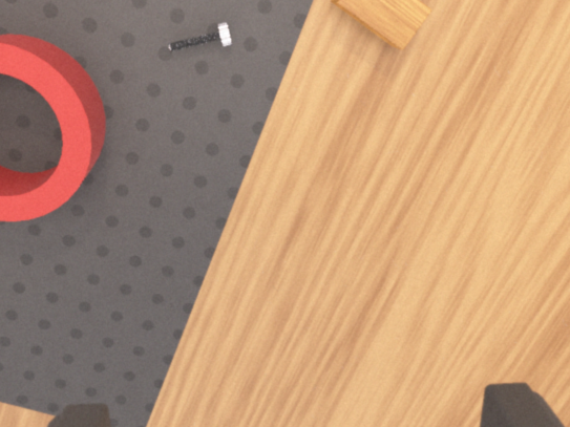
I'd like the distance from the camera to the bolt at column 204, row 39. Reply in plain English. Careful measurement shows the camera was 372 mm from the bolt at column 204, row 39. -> The bolt at column 204, row 39 has a depth from the camera of 372 mm.
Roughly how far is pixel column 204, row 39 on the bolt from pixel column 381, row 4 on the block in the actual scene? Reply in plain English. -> Measured in 3D, the distance from pixel column 204, row 39 on the bolt to pixel column 381, row 4 on the block is 111 mm.
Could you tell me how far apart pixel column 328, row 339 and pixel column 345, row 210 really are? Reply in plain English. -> The distance from pixel column 328, row 339 to pixel column 345, row 210 is 112 mm.
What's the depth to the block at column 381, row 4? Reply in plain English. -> The block at column 381, row 4 is at a depth of 362 mm.
